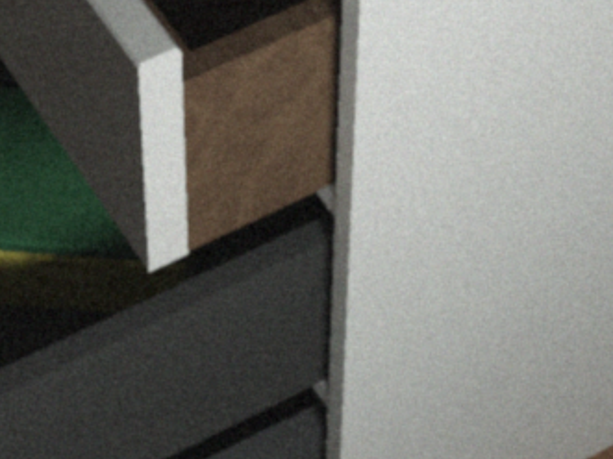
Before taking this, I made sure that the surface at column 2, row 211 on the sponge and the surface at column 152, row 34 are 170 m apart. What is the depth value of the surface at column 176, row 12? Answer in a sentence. The surface at column 176, row 12 sits about 824 mm away.
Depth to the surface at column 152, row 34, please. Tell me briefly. 706 mm.
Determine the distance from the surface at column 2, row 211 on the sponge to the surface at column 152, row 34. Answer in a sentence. 170 m can't be right. It looks like about 168 mm.
